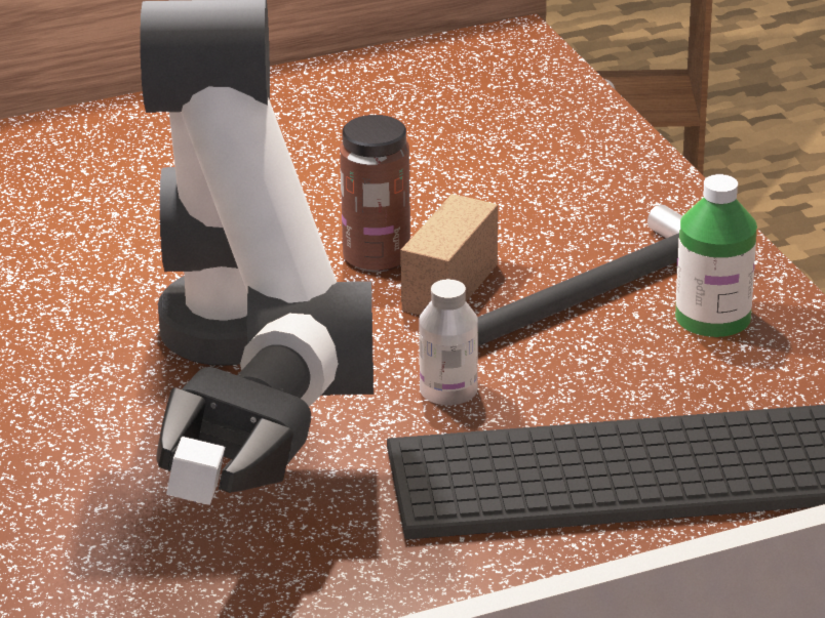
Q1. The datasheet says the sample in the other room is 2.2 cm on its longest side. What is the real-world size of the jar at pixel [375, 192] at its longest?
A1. roughly 15 cm

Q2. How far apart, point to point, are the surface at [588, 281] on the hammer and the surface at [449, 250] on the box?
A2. roughly 14 cm

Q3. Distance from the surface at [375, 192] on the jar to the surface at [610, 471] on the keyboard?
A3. roughly 41 cm

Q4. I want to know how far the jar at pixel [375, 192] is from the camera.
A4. roughly 250 cm

